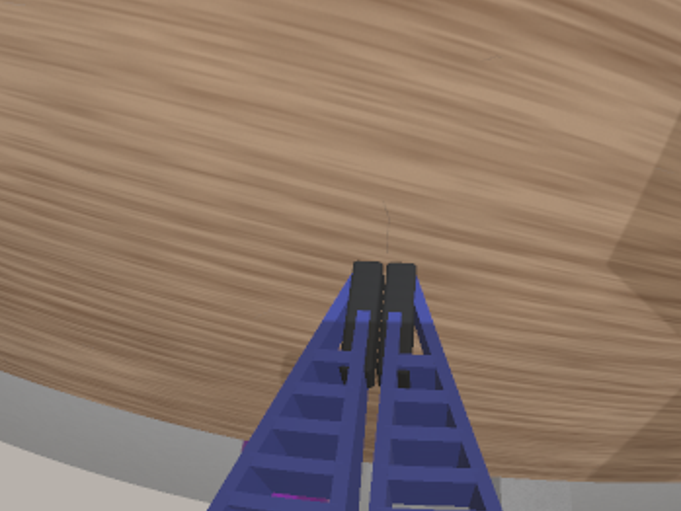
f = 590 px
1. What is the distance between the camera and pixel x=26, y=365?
311 mm, roughly.
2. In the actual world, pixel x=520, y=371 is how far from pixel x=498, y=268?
About 74 mm apart.
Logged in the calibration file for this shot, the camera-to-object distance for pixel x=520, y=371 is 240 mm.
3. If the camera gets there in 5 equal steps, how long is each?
Going by the figure you gave, it's 48 mm.
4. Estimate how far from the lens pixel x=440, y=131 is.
It's 147 mm away.
